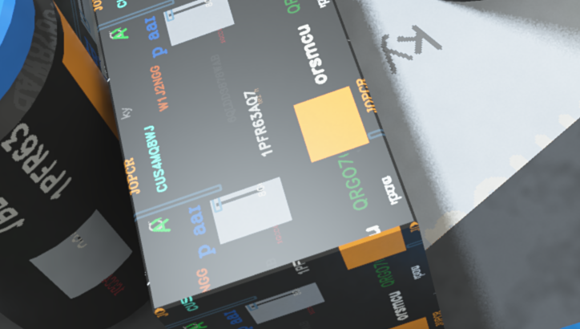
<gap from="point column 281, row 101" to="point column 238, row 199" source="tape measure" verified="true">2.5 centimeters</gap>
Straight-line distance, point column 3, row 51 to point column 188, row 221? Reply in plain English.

Straight-line distance, point column 3, row 51 to point column 188, row 221: 5.1 centimeters.

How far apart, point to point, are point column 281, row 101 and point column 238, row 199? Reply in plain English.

A string stretched from point column 281, row 101 to point column 238, row 199 would measure 2.5 centimeters.

